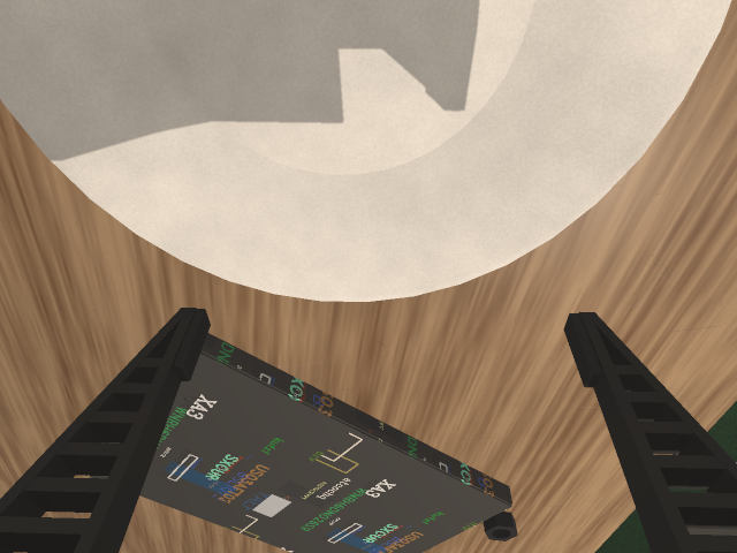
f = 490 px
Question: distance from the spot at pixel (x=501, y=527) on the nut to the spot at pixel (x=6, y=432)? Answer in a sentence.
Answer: It's about 0.315 m.

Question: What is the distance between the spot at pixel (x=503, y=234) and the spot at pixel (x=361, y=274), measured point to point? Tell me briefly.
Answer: Estimated: 0.055 m.

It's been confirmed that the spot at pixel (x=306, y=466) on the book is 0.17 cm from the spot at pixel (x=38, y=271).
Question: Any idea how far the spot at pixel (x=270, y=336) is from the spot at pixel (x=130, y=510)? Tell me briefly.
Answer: Roughly 0.151 m.

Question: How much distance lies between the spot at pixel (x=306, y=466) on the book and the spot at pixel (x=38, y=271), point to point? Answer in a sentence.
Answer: It looks closer to 0.17 m, so I'd double-check that 0.17 cm.

